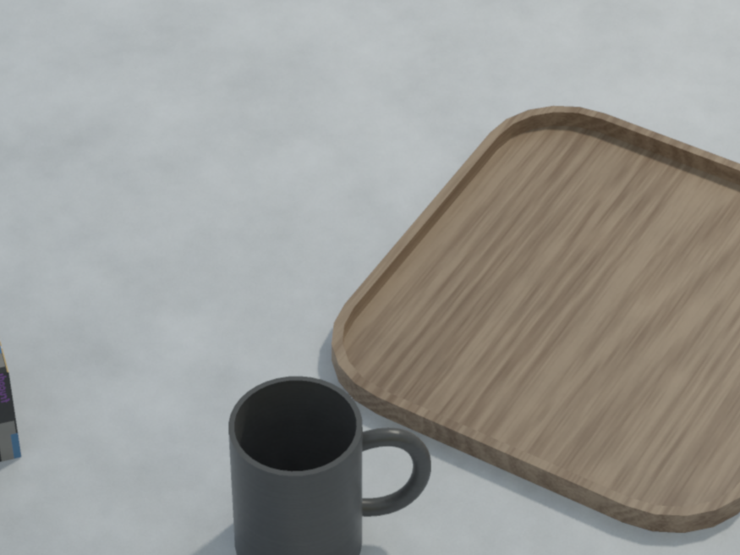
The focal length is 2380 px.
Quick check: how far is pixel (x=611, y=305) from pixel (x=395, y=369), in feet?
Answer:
Approximately 0.5 ft.
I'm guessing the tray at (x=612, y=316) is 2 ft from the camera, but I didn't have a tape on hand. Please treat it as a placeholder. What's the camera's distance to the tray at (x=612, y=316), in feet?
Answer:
It's about 4.6 ft away.
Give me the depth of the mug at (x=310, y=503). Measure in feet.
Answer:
Looks like 3.9 ft.
